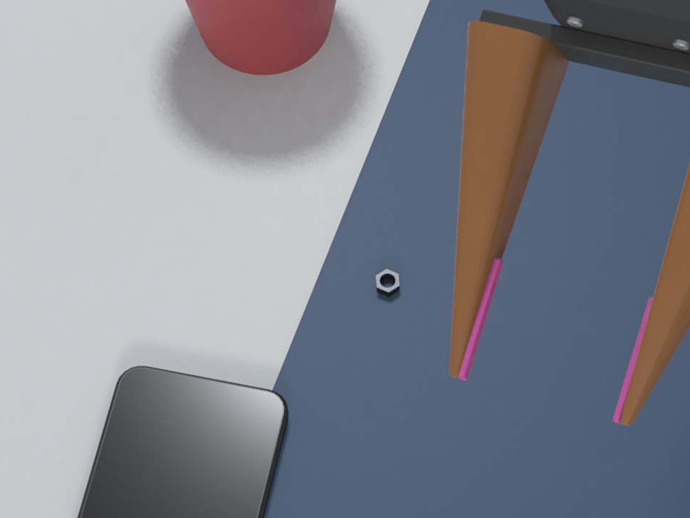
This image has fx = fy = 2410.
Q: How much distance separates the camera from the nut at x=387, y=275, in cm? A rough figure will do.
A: About 102 cm.
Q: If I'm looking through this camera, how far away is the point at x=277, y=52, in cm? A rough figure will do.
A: Somewhere near 105 cm.
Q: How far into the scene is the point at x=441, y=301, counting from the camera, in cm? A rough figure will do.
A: Close to 102 cm.
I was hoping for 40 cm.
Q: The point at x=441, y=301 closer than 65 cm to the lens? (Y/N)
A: N
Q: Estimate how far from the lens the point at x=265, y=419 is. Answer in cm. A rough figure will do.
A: Depth: 98 cm.
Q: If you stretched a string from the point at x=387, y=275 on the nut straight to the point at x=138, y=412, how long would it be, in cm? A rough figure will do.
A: Approximately 12 cm.
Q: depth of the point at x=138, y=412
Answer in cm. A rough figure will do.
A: About 99 cm from the camera.
